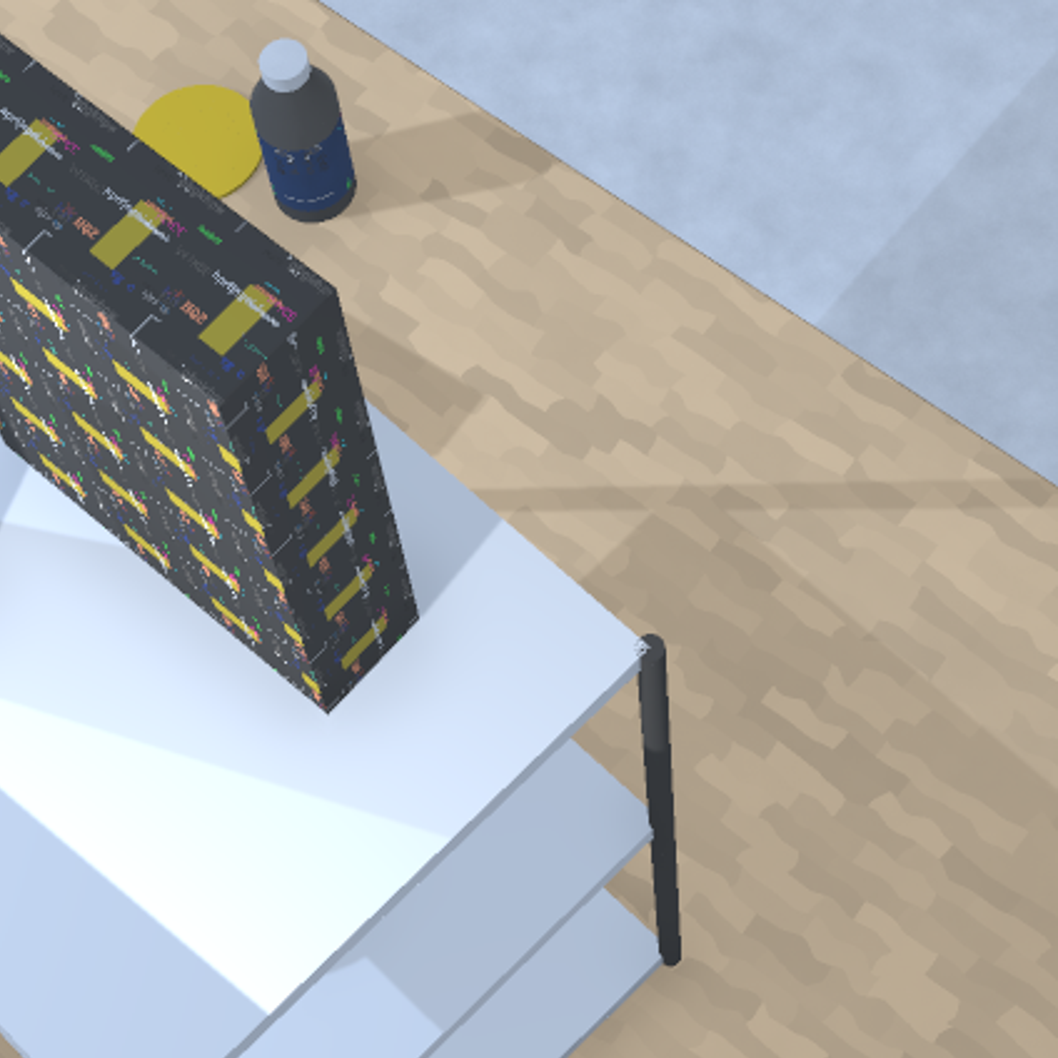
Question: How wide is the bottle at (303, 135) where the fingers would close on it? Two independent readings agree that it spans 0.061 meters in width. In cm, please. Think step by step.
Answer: Real size: about 6.1 cm (given)
So the width is 6.1 cm.
